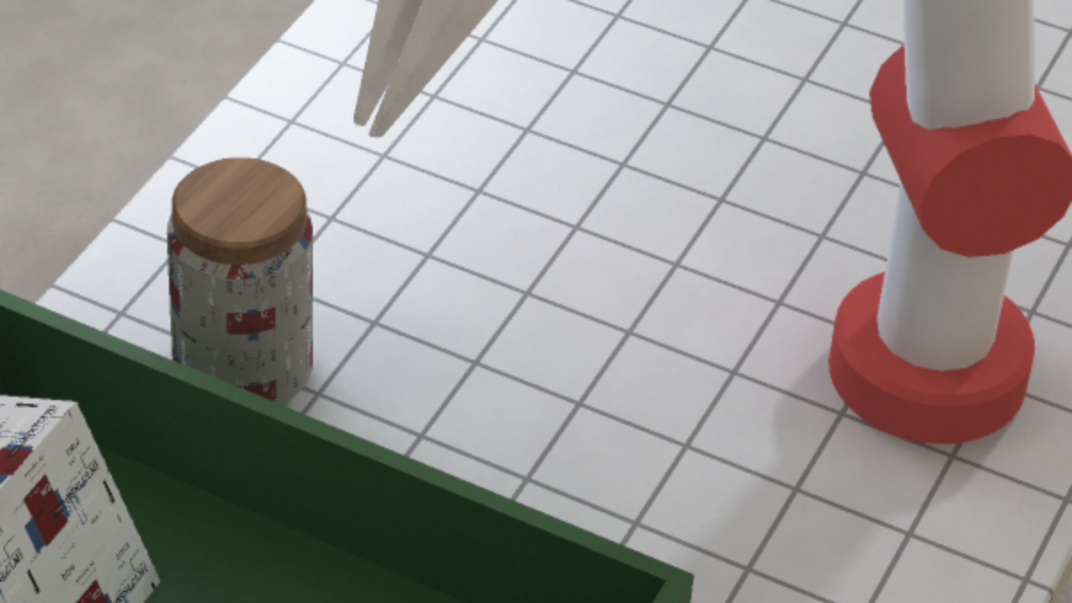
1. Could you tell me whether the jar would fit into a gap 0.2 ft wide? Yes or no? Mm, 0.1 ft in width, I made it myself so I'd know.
Yes.
